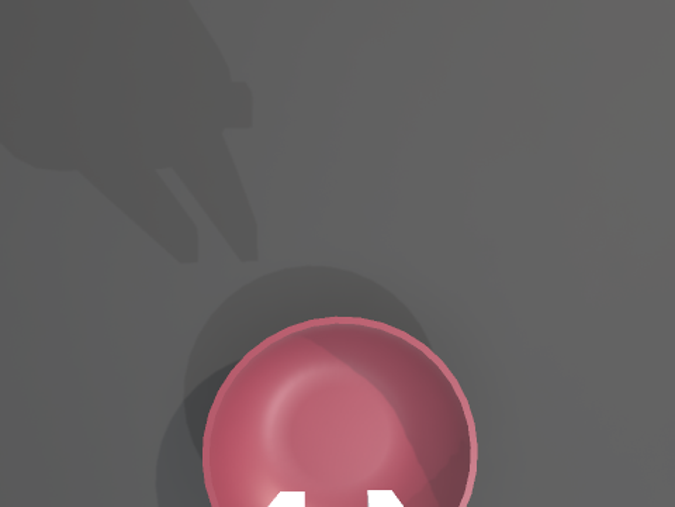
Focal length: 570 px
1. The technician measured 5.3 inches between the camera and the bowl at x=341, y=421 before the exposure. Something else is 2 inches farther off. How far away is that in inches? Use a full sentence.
That comes to 7.3 inches.
